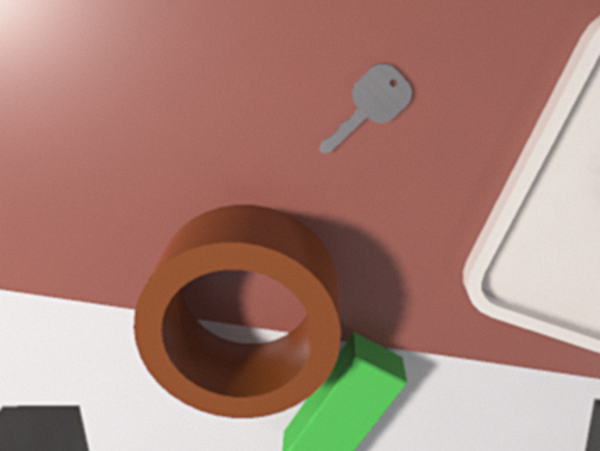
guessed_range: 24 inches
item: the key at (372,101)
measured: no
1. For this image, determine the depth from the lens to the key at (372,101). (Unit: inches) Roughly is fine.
12 inches
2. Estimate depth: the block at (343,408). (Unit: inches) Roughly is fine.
14 inches
